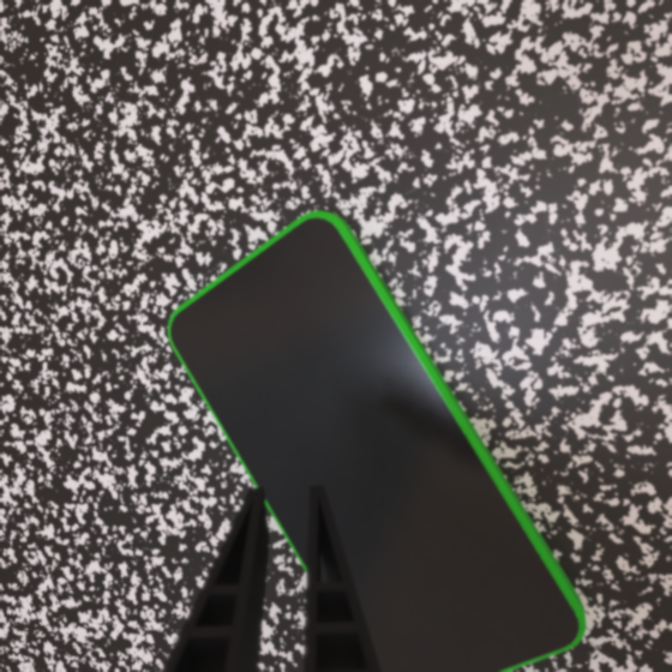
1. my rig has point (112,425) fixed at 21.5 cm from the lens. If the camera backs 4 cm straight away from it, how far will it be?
25.5 cm
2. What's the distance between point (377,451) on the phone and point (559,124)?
10.5 cm
